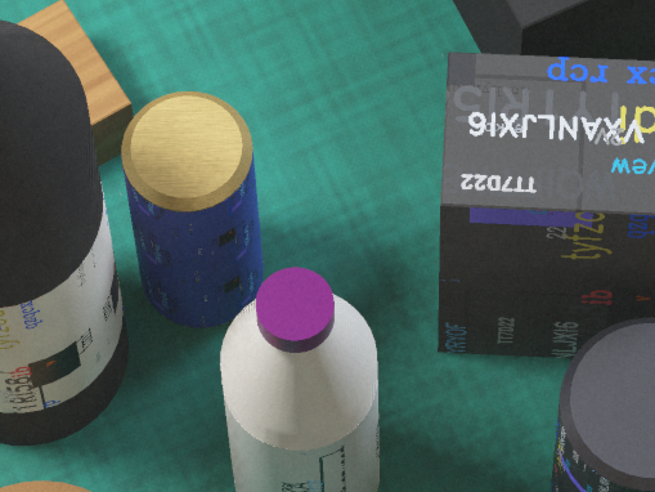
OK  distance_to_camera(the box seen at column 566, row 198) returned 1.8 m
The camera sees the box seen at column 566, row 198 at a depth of 1.8 m.
